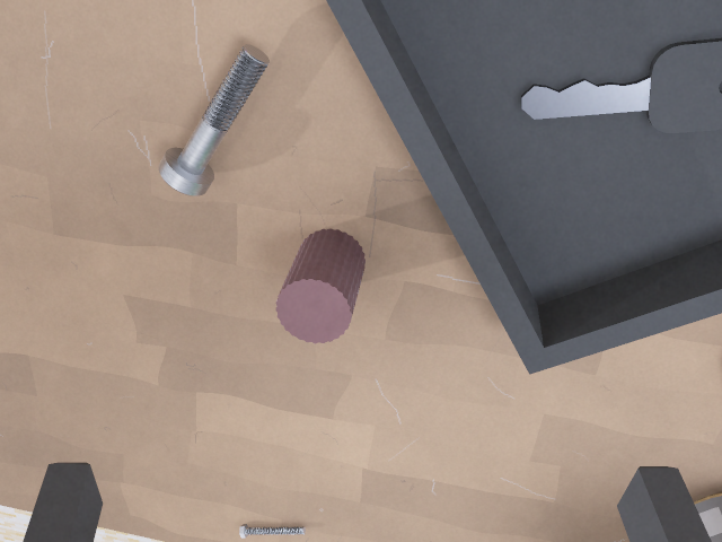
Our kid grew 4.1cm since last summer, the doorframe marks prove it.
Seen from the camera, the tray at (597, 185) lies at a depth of 18.6cm.
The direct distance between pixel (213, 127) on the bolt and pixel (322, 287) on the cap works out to 5.1cm.
